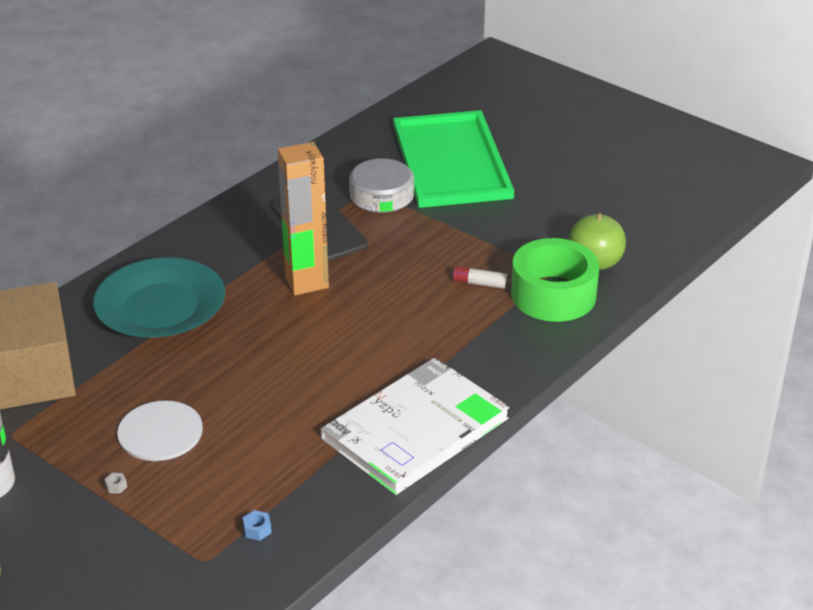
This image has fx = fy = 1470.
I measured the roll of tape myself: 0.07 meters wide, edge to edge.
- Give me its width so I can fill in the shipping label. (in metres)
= 0.07
